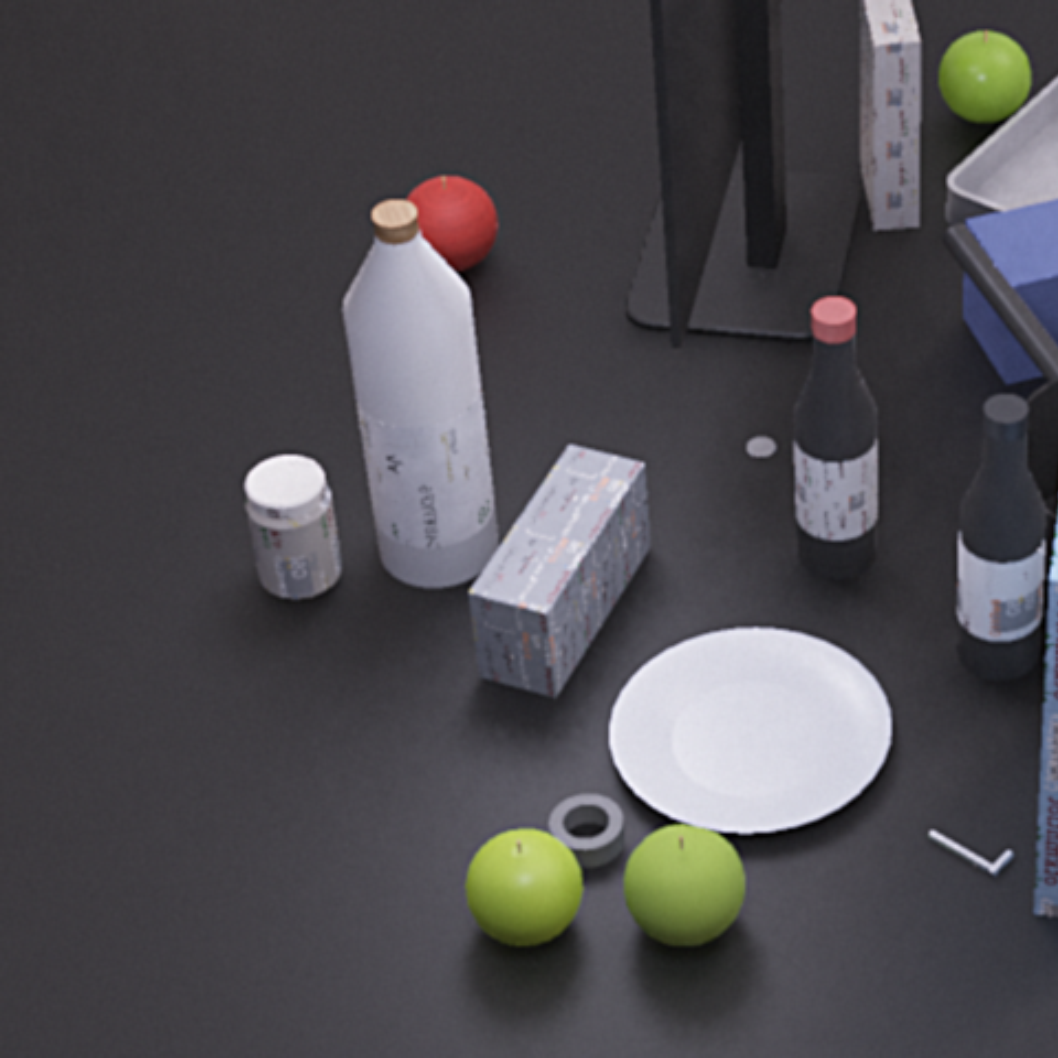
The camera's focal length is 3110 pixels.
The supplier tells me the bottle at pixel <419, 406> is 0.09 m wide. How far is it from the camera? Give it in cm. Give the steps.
Real size ~ 9.0 cm (given)
Edge pixels: (357, 401), (479, 385)
Size in pixels = sqrt((479 - 357)**2 + (401 - 385)**2) = 123 px
Distance from the camera = focal length * real size / size in pixels = 3110 * 9.0 / 123 = 227.6 cm
